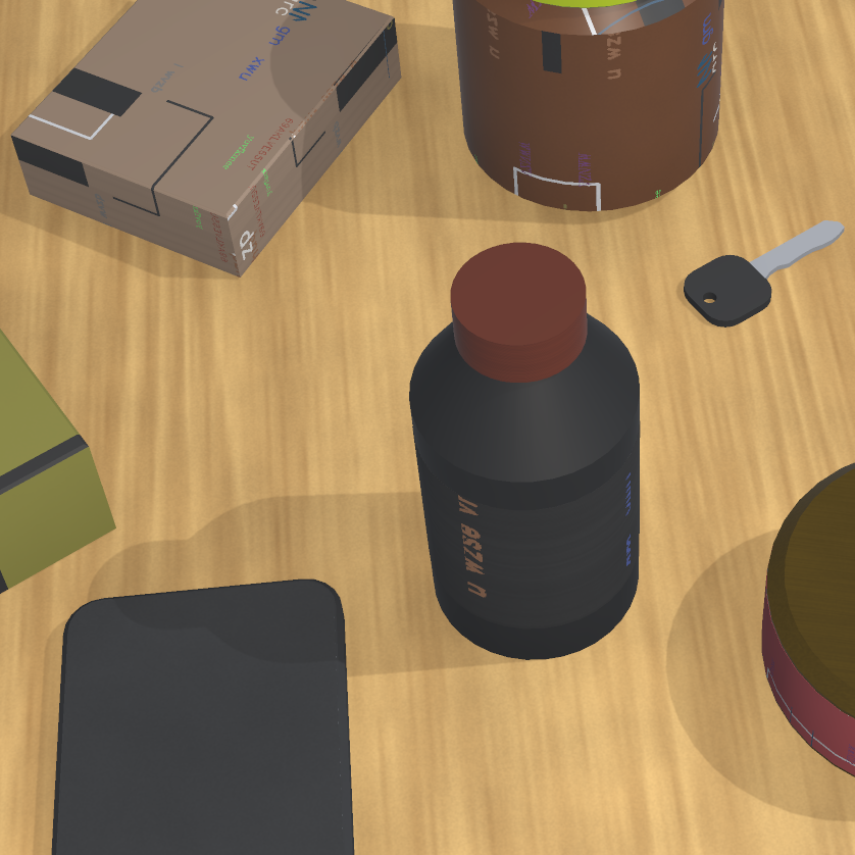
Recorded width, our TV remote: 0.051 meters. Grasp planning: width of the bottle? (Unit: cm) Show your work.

Distance from the camera ≈ 49.5 cm
Endpoints: (415, 451), (639, 451)
Size in the image = 639 - 415 = 224 px
Focal length ≈ 2130 px
Real size = distance from the camera × size in the image / focal length = 49.5 × 224 / 2130 = 5.2 cm
